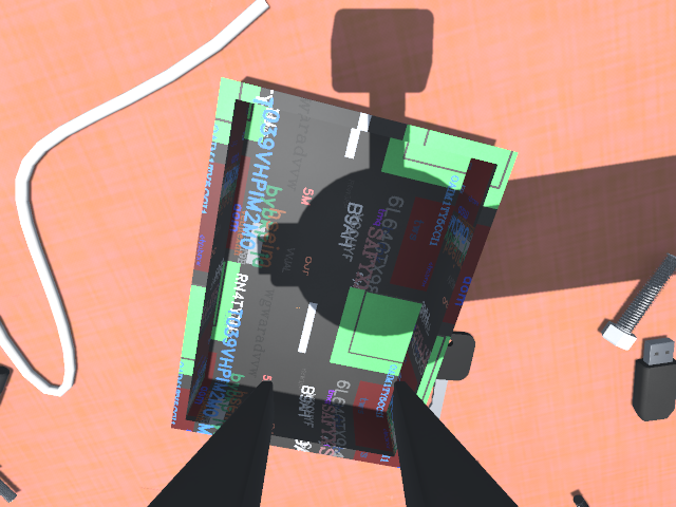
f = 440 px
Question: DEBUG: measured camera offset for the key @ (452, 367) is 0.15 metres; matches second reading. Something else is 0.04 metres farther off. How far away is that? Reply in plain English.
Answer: It works out to 0.19 metres.

